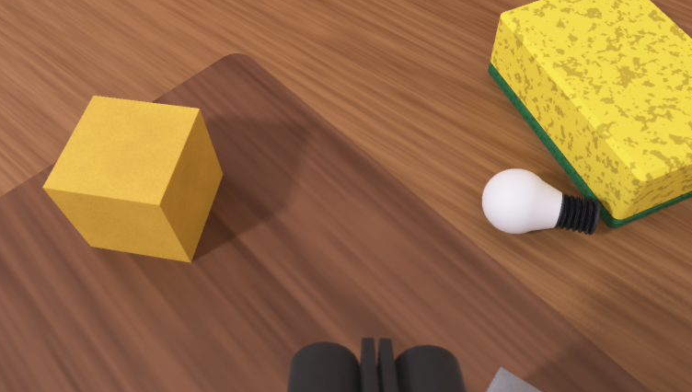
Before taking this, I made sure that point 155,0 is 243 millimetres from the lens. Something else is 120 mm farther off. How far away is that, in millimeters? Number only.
363

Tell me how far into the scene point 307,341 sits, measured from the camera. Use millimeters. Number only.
163

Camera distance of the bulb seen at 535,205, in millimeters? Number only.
166

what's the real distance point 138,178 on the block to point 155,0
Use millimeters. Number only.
118

